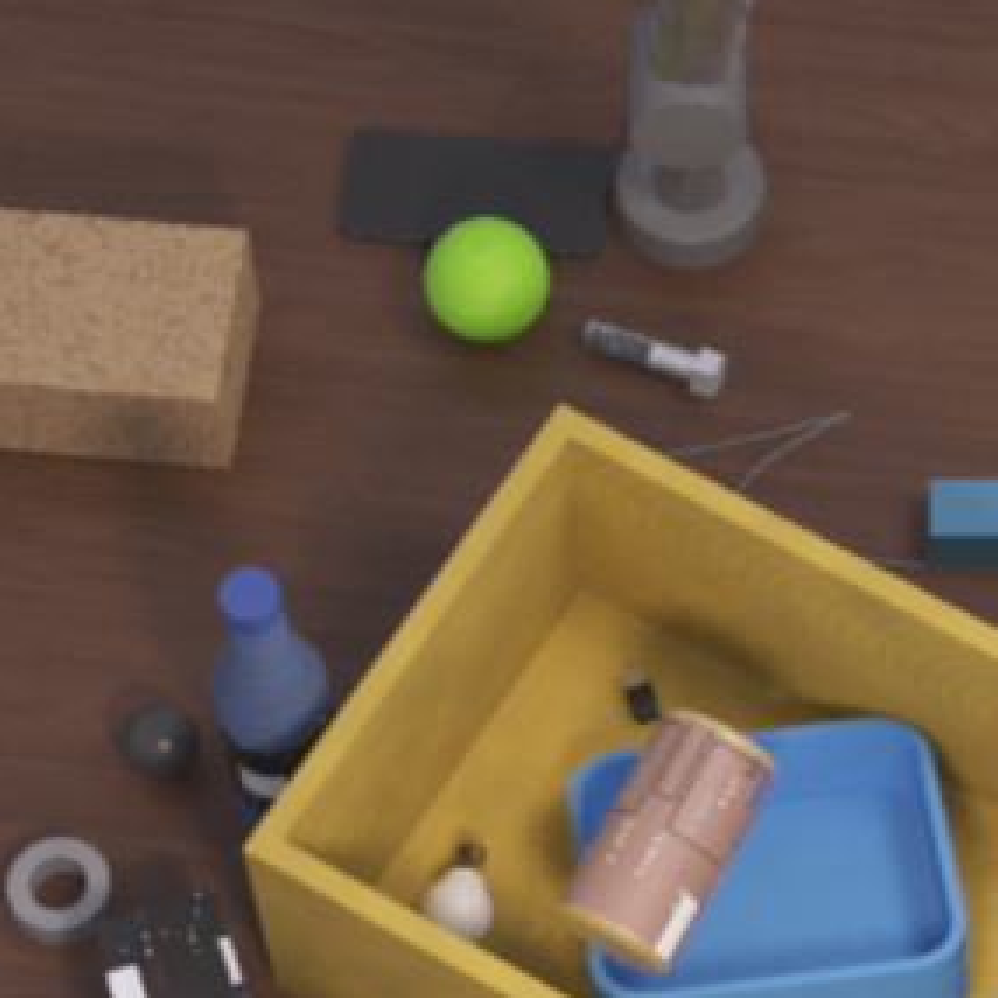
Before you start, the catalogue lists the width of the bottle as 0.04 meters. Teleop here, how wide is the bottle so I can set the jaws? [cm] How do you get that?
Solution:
Physical size = 4.0 cm (from the question)
No estimate is needed, so the answer is 4.0 cm.
